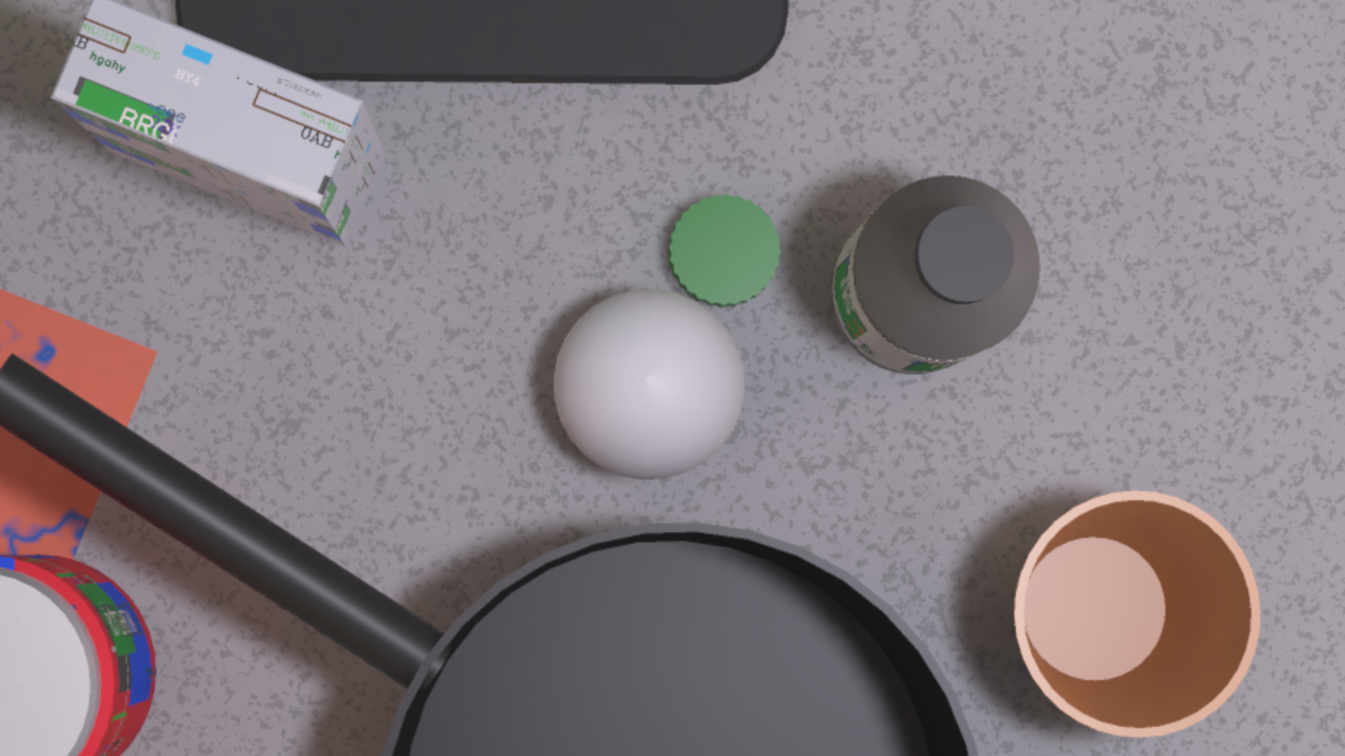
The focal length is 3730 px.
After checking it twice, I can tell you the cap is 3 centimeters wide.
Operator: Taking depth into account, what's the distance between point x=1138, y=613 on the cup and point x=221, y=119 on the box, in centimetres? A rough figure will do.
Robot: 30
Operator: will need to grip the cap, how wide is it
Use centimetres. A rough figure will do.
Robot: 3
